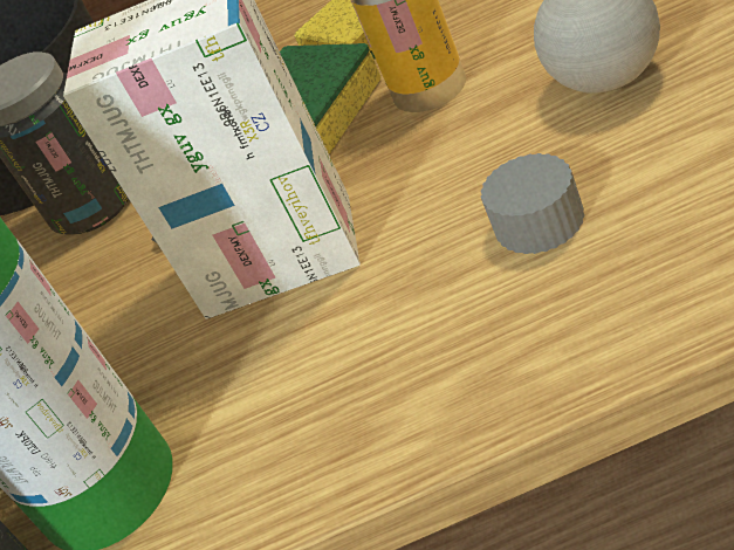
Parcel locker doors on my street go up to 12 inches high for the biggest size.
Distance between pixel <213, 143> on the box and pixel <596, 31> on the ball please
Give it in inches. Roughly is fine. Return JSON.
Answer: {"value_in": 9}
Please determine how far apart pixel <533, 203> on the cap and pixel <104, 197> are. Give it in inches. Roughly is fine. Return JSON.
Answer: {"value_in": 12}
